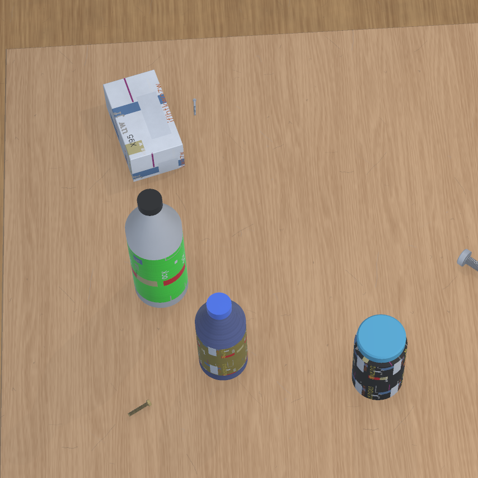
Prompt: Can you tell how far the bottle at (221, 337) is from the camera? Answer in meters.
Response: 2.11 m.

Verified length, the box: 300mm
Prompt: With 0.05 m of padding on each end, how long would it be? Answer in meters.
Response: 0.4 m.

